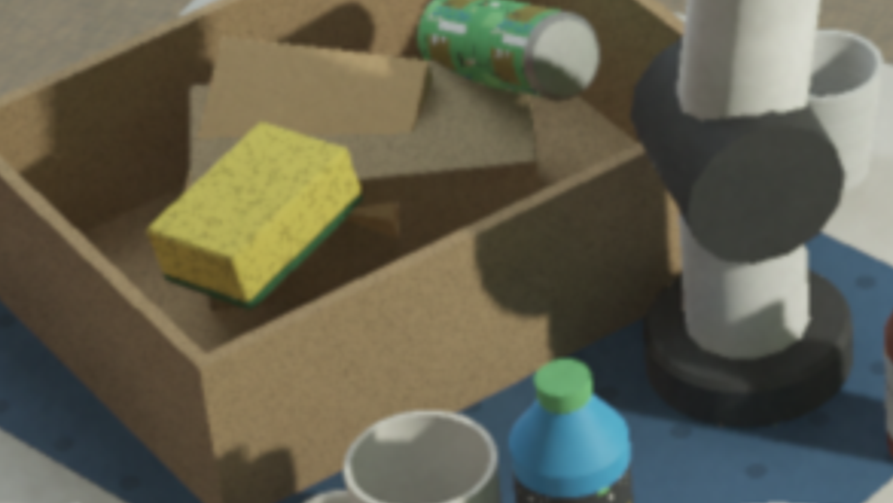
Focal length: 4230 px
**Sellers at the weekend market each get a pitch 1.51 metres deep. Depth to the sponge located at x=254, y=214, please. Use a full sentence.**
Relative to the camera, the sponge located at x=254, y=214 sits at a depth of 2.44 metres.

